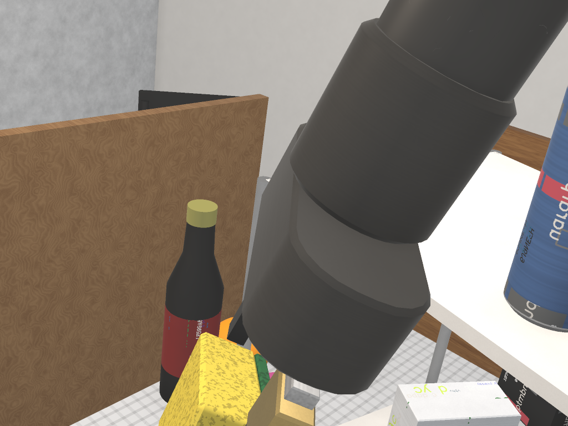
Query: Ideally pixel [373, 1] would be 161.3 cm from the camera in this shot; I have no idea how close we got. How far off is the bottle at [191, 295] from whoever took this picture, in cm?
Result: 67.5
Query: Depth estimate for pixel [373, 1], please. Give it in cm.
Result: 297.2
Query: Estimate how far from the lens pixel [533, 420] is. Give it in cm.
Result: 76.7
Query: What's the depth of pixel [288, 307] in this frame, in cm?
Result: 19.8
